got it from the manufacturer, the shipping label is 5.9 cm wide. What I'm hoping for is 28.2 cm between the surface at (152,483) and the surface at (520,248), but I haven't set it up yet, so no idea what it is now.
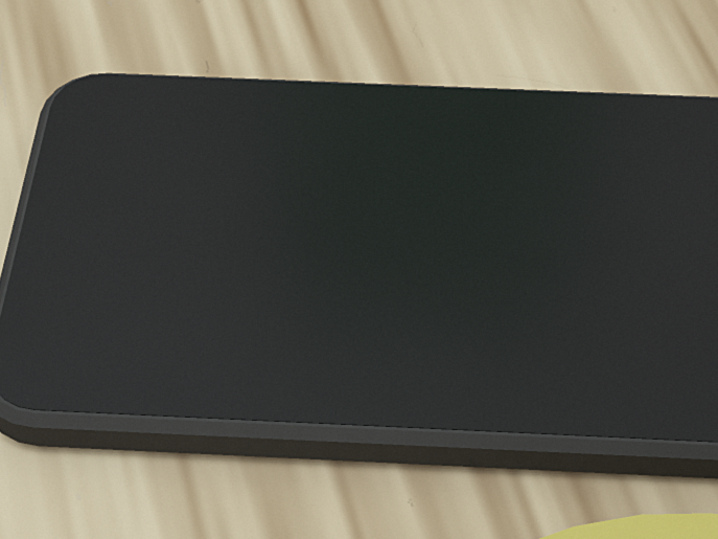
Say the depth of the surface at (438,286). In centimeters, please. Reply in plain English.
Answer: It's 26.6 cm away.
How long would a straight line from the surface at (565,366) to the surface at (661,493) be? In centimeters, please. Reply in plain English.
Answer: Looks like 2.3 cm.
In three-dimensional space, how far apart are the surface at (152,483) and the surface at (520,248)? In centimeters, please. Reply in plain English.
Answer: Roughly 6.8 cm.
